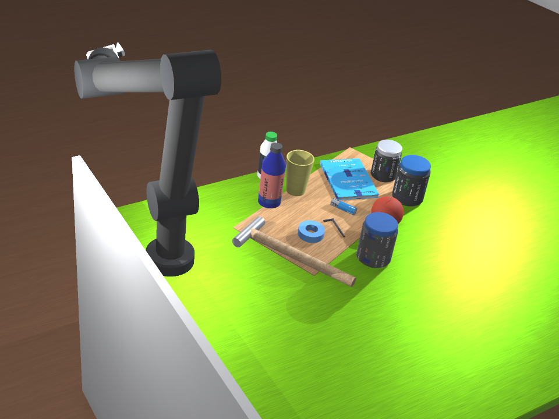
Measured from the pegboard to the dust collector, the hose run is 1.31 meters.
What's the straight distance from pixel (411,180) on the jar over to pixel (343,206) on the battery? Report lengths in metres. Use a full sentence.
A straight line from pixel (411,180) on the jar to pixel (343,206) on the battery would be 0.19 meters long.

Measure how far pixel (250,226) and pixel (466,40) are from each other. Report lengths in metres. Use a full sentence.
The segment joining pixel (250,226) and pixel (466,40) has a length of 3 meters.

